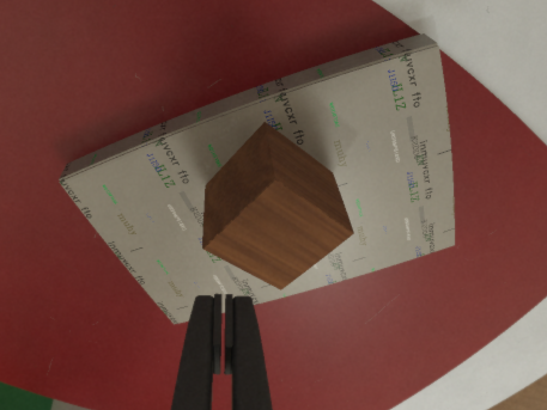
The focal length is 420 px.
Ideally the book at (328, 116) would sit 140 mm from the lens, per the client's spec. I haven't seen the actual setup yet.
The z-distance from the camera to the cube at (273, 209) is 145 mm.
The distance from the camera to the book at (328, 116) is 170 mm.
